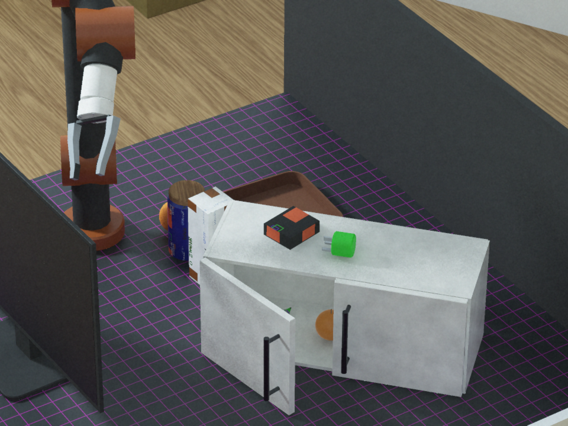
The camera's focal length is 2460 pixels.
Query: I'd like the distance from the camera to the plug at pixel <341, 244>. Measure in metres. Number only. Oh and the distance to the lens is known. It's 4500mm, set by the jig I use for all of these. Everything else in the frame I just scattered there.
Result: 4.5
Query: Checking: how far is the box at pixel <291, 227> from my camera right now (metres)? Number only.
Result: 4.55
